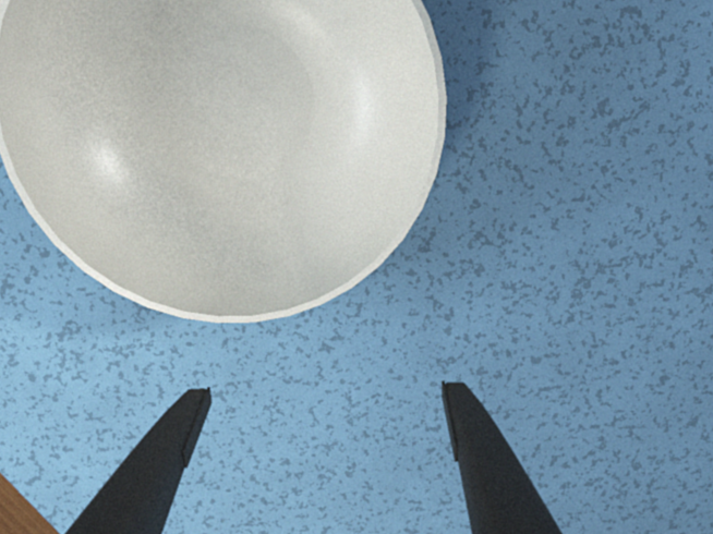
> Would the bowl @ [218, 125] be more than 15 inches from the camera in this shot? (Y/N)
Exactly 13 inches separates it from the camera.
N
